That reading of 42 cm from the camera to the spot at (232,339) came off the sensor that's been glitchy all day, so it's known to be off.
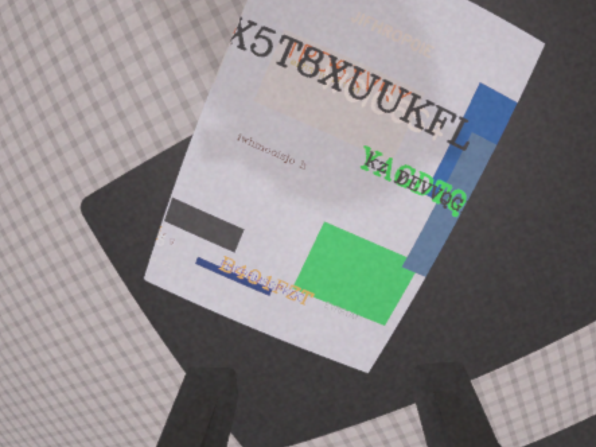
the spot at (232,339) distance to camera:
35 cm
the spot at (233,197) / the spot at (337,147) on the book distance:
6.4 cm
